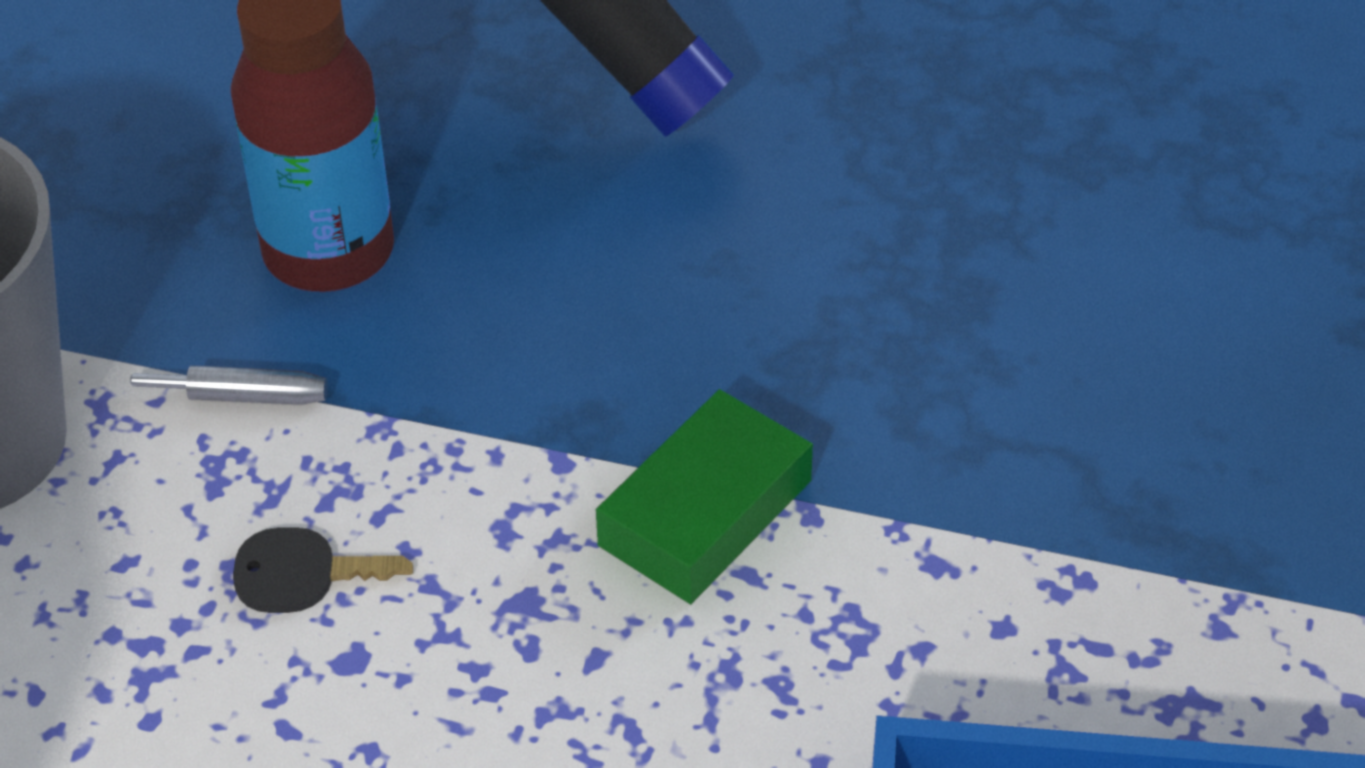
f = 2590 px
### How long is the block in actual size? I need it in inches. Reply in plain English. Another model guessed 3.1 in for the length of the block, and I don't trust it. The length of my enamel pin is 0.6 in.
It's 2.4 in long.

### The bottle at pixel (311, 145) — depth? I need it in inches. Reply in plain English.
30 in or so.

